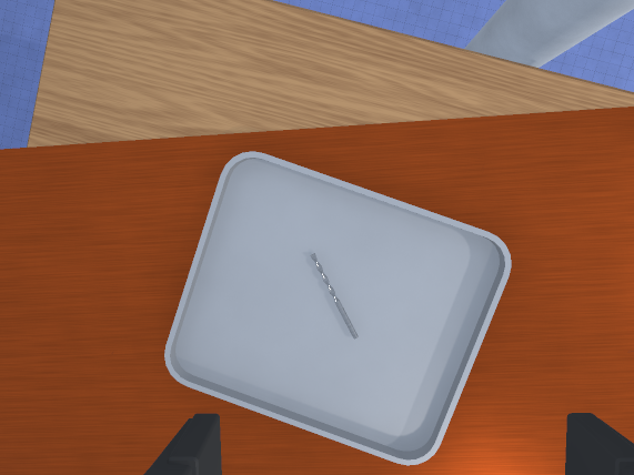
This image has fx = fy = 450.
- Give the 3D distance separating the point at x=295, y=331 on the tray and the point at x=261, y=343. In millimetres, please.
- roughly 24mm
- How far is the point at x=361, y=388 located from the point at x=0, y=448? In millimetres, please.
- roughly 253mm
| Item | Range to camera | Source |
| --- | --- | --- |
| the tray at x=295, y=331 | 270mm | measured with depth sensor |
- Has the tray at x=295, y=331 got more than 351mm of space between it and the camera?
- nope
